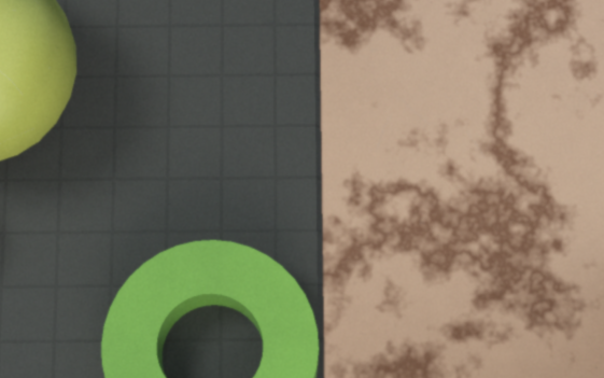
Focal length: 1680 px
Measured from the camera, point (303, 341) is 0.505 meters away.
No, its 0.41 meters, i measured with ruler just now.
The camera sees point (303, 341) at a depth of 0.41 meters.
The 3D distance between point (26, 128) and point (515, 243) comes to 0.757 meters.
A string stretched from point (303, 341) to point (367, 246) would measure 0.725 meters.
